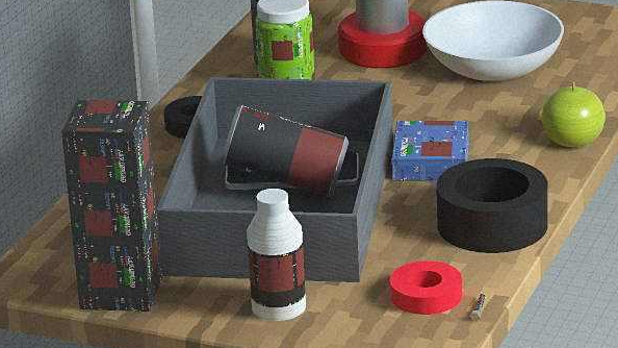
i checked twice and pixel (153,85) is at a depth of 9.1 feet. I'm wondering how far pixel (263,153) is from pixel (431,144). 0.5 feet.
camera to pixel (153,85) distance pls 9.1 feet.
